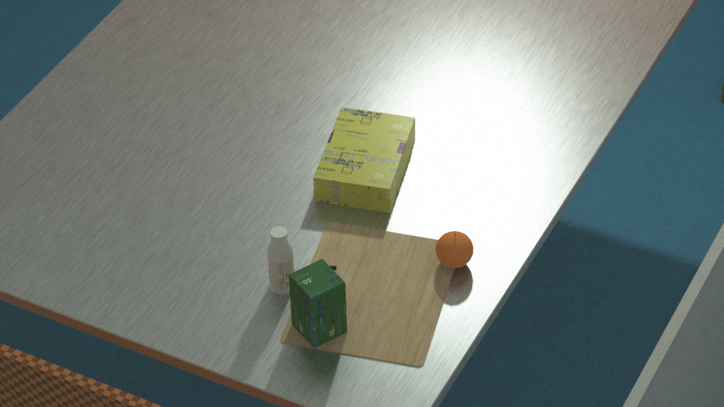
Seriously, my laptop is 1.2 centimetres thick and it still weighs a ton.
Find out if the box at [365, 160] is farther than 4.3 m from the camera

No.

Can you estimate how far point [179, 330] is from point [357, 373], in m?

Just about 0.33 m.

